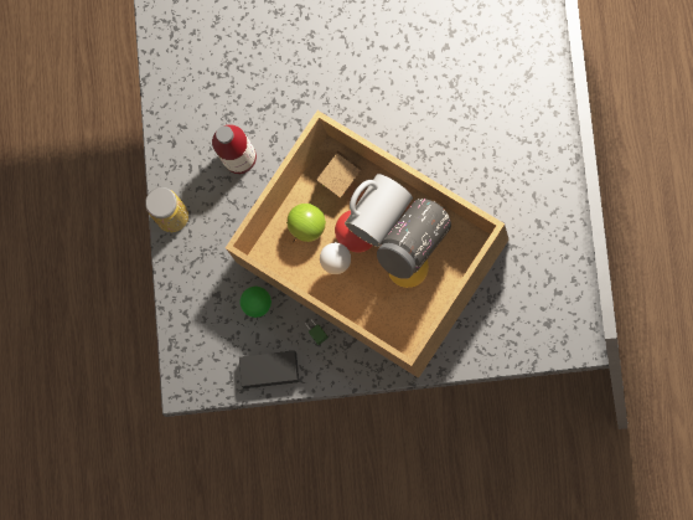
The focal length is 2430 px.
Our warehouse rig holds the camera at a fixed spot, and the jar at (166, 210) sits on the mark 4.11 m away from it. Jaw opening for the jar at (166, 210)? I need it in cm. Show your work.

Depth ~ 411.0 cm, as given
Edges: (154, 220), (179, 198)
Size in pixels = sqrt((179 - 154)**2 + (220 - 198)**2) = 33 px
Real size = depth * size in pixels / focal length = 411.0 * 33 / 2430 = 5.6 cm
